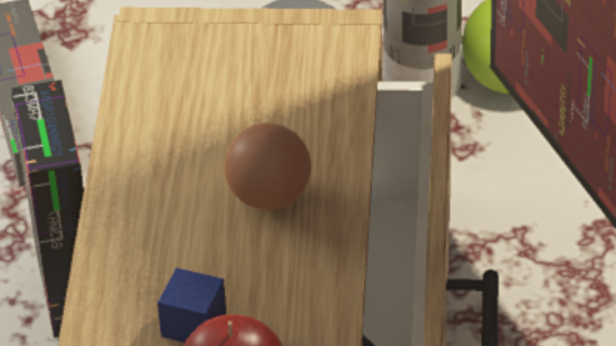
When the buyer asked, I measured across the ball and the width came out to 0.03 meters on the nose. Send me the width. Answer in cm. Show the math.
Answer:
Actual span ≈ 3.0 cm (given)
Answer: 3.0 cm
